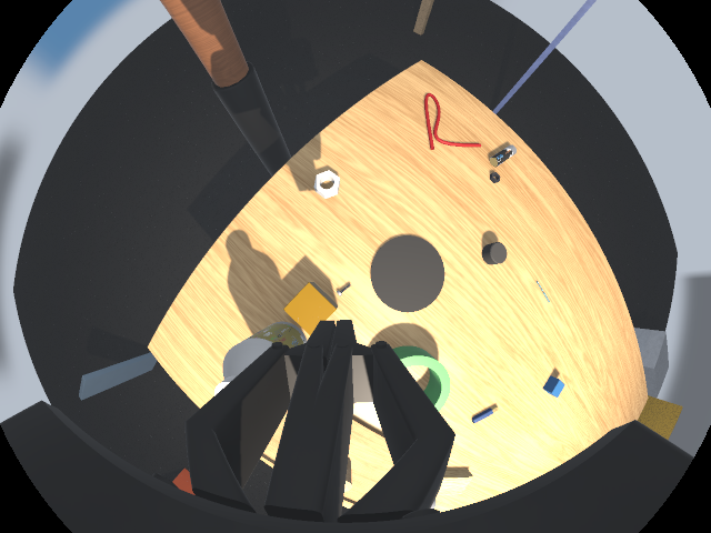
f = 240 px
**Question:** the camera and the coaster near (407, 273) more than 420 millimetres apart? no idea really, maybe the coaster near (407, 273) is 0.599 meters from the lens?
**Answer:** Nope.

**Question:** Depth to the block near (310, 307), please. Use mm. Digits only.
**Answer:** 271

